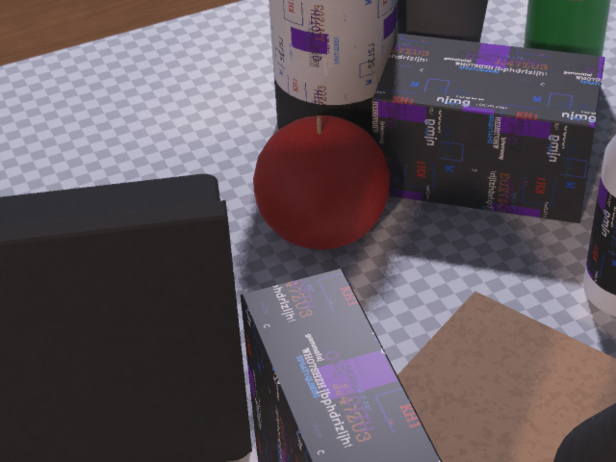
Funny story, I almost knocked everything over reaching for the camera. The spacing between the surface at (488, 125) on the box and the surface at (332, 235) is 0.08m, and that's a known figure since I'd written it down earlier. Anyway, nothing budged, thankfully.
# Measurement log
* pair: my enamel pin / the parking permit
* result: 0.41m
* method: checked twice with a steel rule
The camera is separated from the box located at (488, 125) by 0.49m.
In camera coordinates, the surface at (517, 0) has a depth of 0.65m.
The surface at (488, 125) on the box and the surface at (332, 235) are 0.08m apart.
